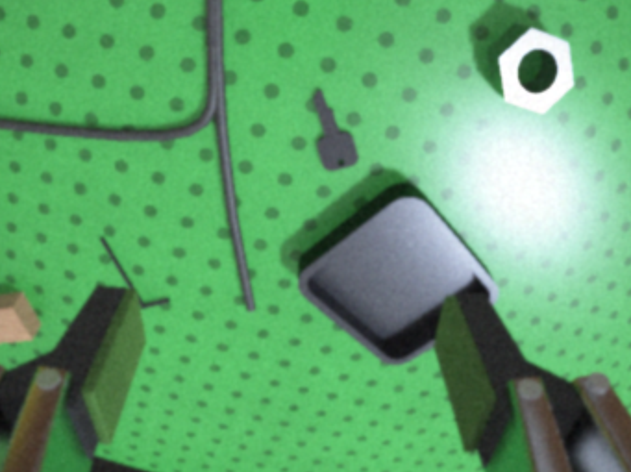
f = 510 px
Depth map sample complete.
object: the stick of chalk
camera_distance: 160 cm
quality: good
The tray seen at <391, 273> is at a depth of 31 cm.
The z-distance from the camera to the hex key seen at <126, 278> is 31 cm.
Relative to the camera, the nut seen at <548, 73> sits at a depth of 24 cm.
